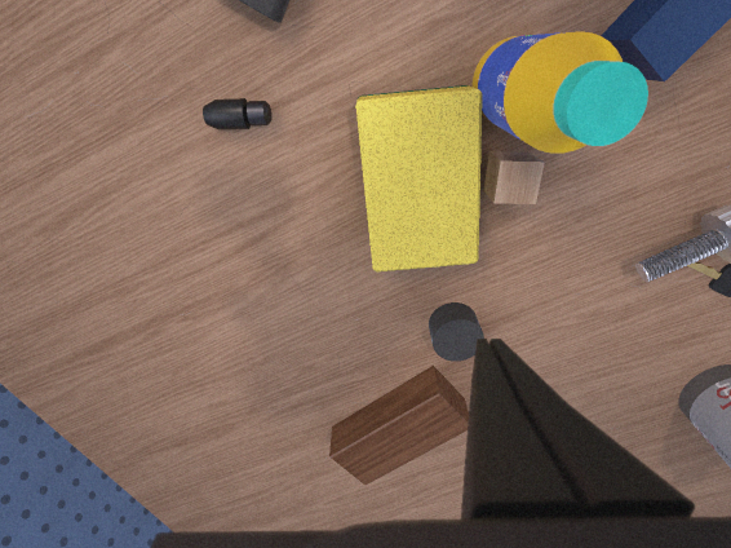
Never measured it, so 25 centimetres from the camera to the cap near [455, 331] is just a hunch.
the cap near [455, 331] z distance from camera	32 centimetres.
